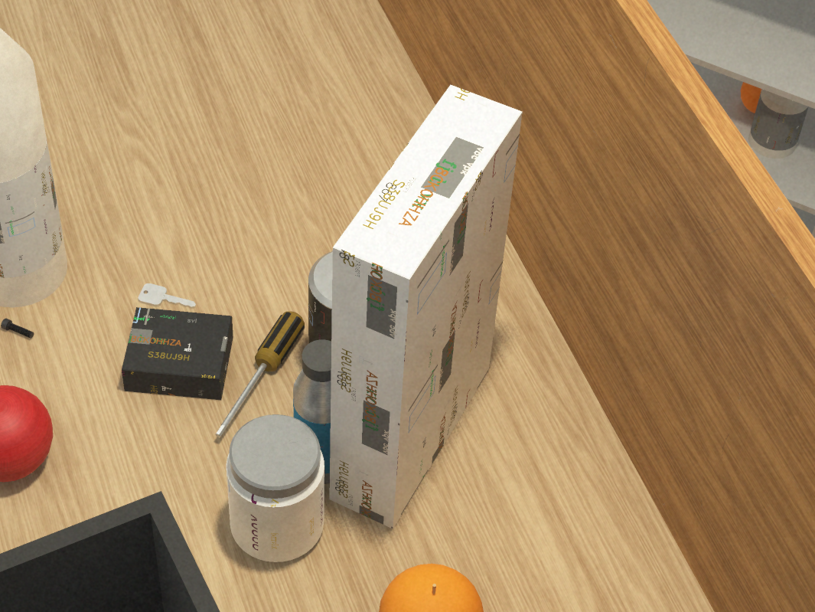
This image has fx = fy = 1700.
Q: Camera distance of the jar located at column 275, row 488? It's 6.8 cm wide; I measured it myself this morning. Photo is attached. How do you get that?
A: Real size ≈ 6.8 cm (your figure)
Endpoints: (227, 488), (324, 488)
Size in pixels = 324 - 227 = 97 px
Depth = focal length * real size / size in pixels = 1700 * 6.8 / 97 = 119.2 cm
